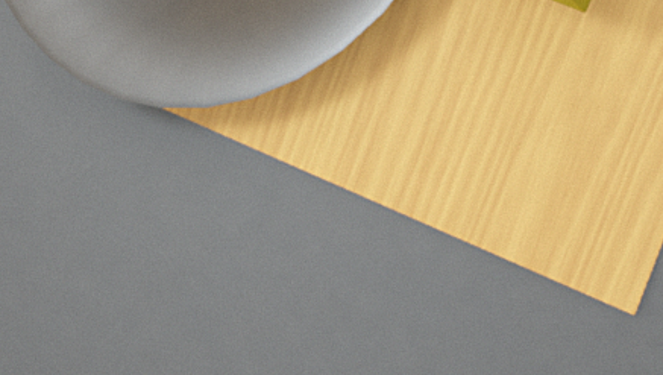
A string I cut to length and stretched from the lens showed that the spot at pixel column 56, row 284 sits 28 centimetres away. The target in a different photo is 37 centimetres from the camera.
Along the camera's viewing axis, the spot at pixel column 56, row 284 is 28 centimetres out.
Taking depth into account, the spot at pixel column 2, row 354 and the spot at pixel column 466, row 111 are 16.6 centimetres apart.
